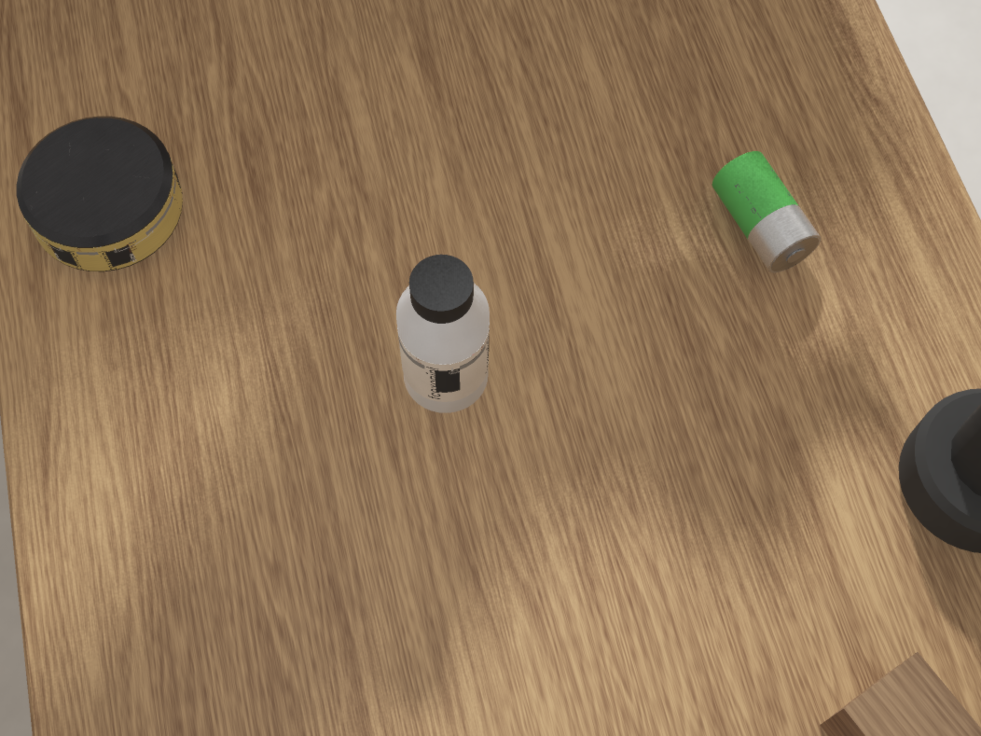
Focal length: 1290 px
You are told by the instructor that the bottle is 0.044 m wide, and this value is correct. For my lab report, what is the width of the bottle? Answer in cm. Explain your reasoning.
Physical size ≈ 4.4 cm (your figure)
So the width is 4.4 cm.
